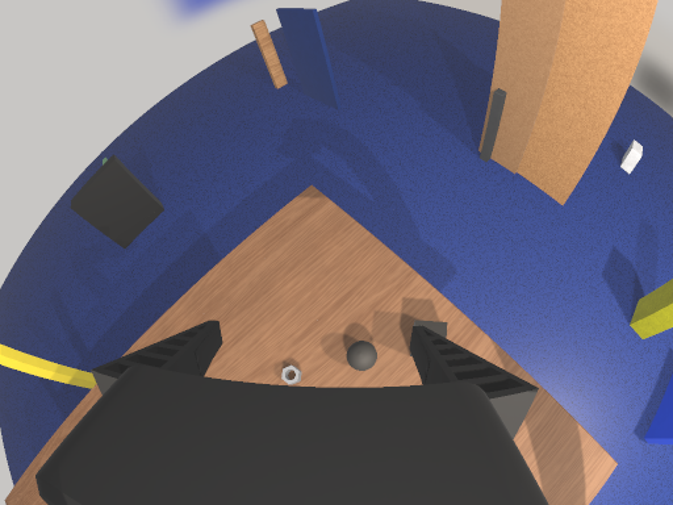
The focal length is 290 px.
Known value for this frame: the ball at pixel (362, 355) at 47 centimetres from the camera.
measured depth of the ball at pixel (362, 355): 47 centimetres
